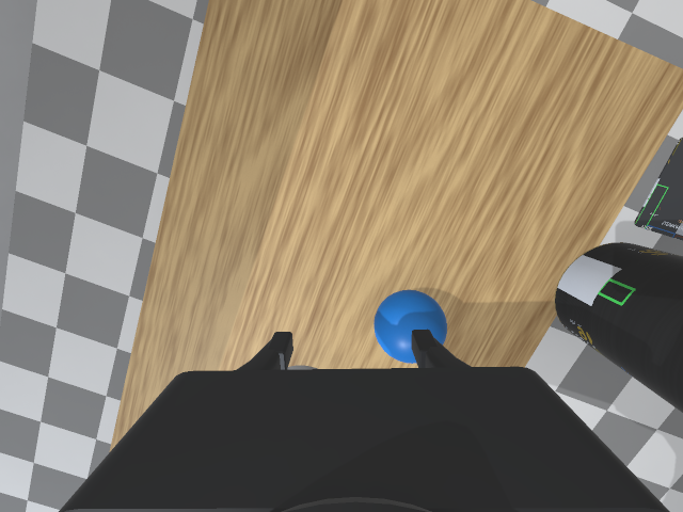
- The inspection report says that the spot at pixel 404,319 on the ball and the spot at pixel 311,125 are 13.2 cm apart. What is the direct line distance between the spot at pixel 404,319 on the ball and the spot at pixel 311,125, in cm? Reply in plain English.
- Straight line: 13.2 cm.
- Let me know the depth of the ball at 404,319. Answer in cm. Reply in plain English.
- Depth: 18.3 cm.
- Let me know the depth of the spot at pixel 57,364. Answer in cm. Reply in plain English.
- The camera is 24.5 cm from the spot at pixel 57,364.
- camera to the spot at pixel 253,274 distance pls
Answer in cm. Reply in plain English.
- 22.1 cm.
